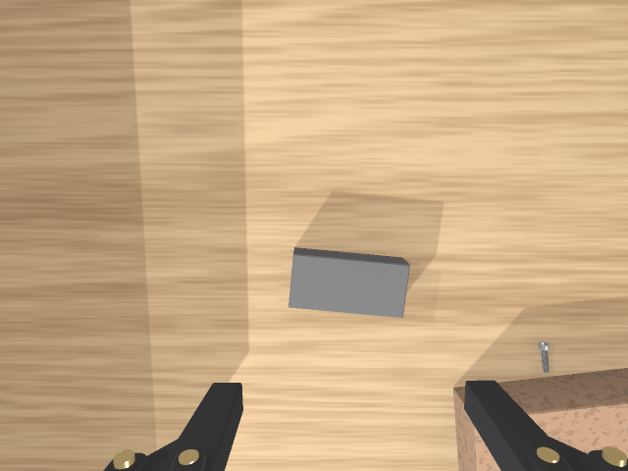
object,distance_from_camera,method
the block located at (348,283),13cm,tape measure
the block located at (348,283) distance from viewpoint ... 13cm
